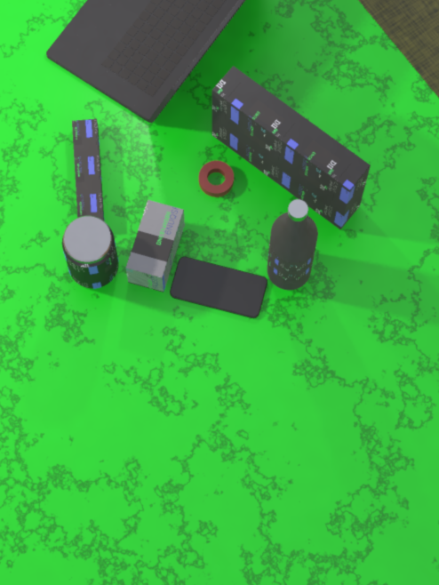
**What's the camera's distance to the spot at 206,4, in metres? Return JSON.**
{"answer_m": 2.81}

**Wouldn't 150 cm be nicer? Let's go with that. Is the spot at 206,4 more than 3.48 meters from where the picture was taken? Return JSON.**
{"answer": false}

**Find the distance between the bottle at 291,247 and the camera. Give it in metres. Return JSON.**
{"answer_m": 2.47}

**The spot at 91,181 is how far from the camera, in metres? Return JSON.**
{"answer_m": 2.68}

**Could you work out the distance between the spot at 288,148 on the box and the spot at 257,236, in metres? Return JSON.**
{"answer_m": 0.21}

